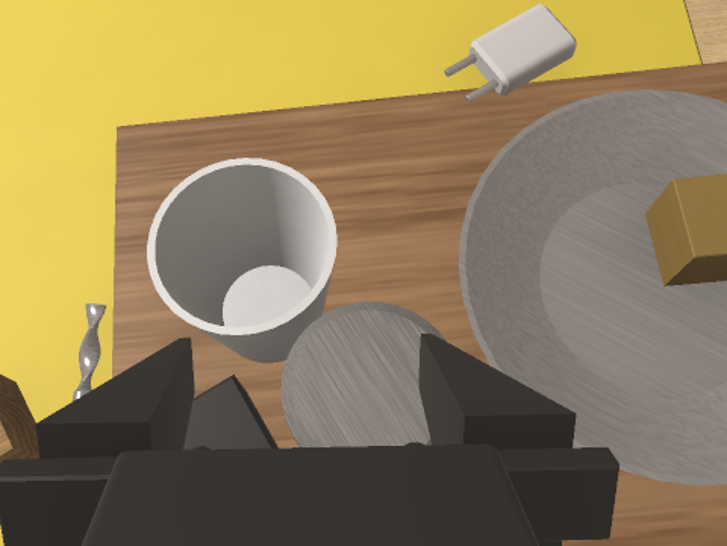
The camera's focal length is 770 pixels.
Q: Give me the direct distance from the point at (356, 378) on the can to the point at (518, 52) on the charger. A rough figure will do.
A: 10 in
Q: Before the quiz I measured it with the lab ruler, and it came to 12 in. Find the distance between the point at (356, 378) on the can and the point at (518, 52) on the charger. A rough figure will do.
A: 12 in
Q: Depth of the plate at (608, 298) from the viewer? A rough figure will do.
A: 18 in
